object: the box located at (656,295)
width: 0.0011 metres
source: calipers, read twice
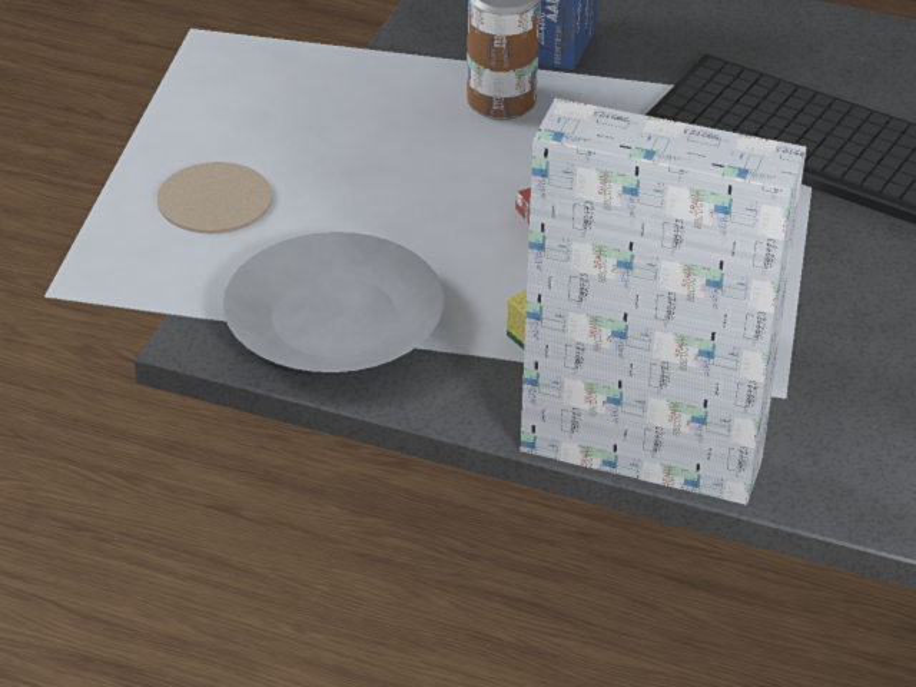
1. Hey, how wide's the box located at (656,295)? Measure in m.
Roughly 0.18 metres. The 0.0011 metres figure must have the wrong number or unit.
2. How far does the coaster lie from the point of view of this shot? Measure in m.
Its depth is about 1.91 metres.
